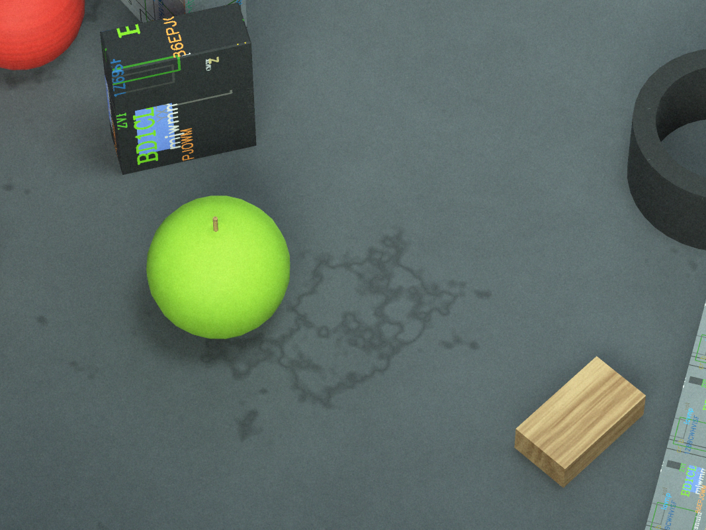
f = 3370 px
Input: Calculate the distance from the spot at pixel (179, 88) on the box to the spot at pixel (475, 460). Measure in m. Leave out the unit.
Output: 0.25
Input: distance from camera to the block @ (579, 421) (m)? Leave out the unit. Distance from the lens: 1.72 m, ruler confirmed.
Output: 1.72
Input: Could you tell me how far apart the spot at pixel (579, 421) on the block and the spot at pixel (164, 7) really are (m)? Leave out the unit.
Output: 0.33
